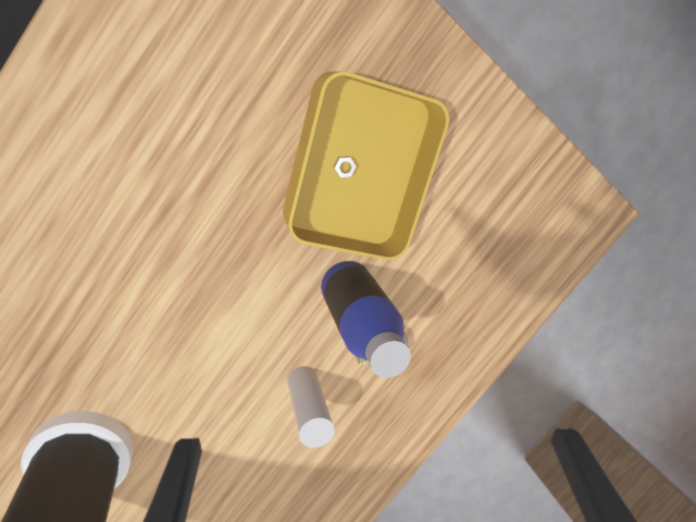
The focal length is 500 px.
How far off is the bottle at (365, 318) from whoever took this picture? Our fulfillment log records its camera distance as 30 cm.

30 cm.

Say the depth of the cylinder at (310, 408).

About 34.9 cm.

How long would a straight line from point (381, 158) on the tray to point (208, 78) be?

About 12.5 cm.

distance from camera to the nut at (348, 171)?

About 34.4 cm.

